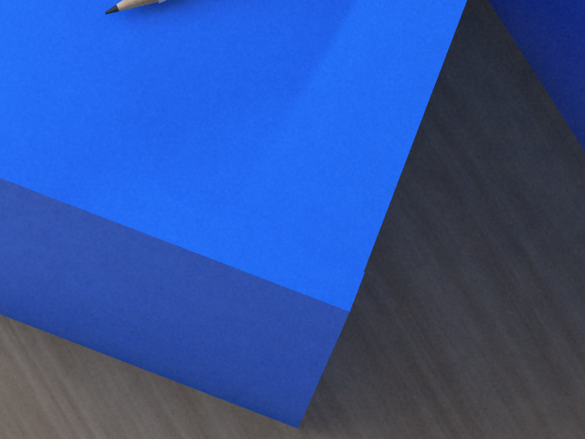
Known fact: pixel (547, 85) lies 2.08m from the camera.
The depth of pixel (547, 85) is 2.08m.
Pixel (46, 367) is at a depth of 2.06m.
